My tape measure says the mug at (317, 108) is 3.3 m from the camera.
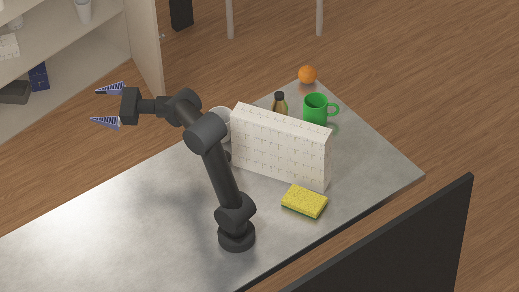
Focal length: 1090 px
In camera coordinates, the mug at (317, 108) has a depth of 3.3 m.
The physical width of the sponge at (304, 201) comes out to 0.08 m.
